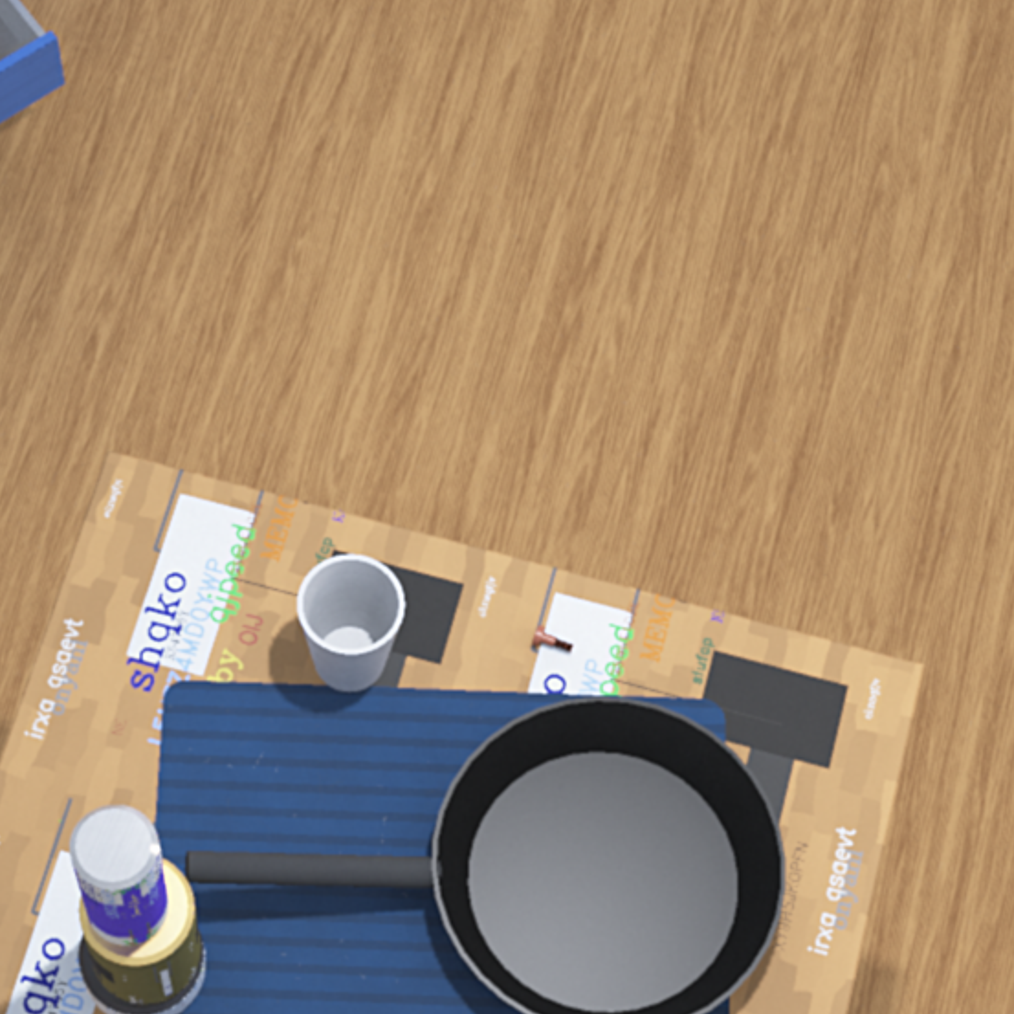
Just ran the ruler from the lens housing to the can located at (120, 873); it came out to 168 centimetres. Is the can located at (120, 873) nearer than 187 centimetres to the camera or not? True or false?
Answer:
true
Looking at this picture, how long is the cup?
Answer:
It's 10 centimetres long.
